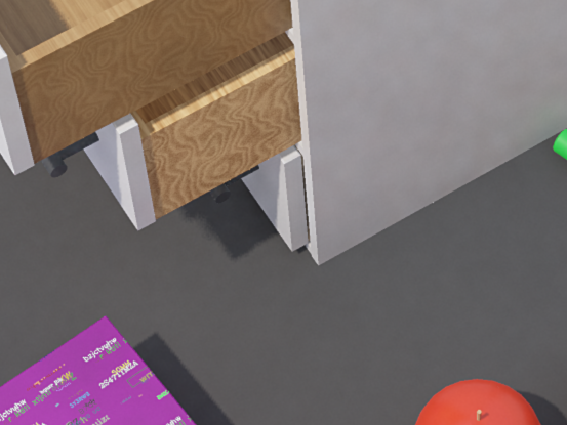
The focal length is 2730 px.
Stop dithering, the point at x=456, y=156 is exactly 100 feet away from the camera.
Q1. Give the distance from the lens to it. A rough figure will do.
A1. 100 feet can't be right. It looks like about 6 feet.

